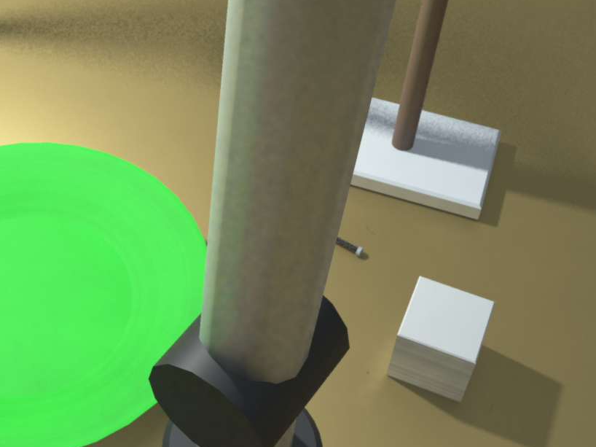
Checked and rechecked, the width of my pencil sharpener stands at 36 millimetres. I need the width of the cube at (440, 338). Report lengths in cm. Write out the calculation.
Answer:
Depth ~ 60.5 cm
Edge pixels: (401, 324), (479, 352)
Span in pixels = sqrt((479 - 401)**2 + (352 - 324)**2) = 83 px
Focal length ~ 1060 px
Physical span = depth * span in pixels / focal length = 60.5 * 83 / 1060 = 4.7 cm
